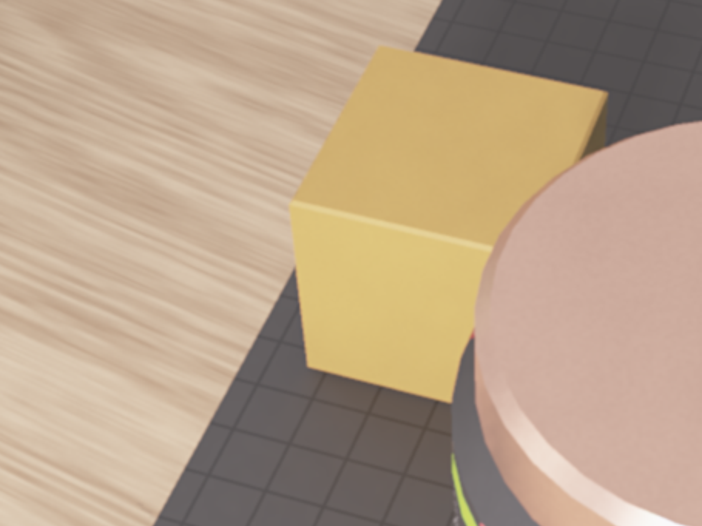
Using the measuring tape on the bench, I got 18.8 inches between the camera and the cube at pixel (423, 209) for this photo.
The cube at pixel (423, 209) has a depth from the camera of 18.8 inches.
